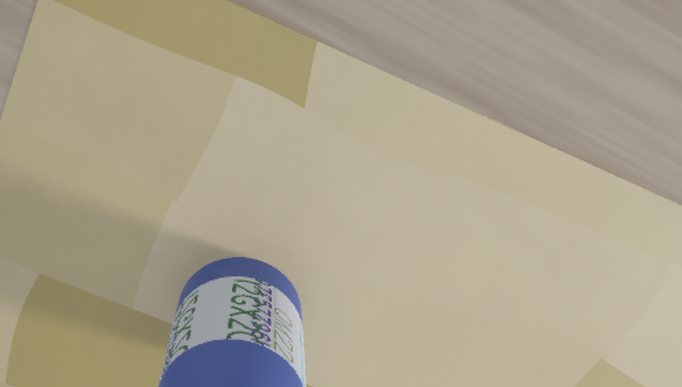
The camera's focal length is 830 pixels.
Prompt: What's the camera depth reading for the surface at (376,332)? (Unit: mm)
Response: It's about 286 millimeters away.

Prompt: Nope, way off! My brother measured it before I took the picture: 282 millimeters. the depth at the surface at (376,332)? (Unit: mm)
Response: It's 282 millimeters, as stated.

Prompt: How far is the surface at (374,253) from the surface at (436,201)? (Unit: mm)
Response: 26 millimeters

